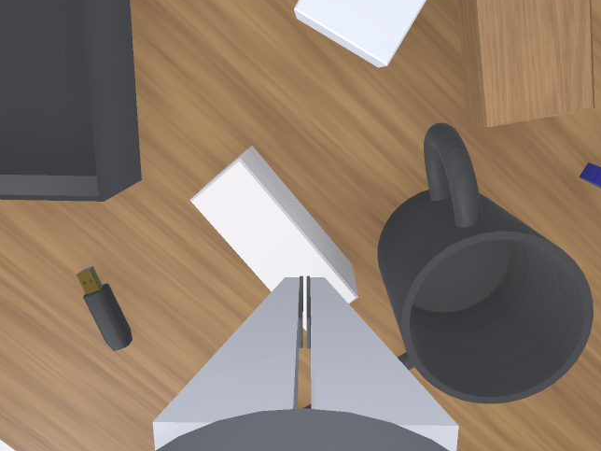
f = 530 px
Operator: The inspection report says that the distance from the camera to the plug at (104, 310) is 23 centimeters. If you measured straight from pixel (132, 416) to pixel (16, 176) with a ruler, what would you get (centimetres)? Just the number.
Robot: 12.4
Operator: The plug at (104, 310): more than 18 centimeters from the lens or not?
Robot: Yes.
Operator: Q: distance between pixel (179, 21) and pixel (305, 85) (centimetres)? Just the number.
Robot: 5.5
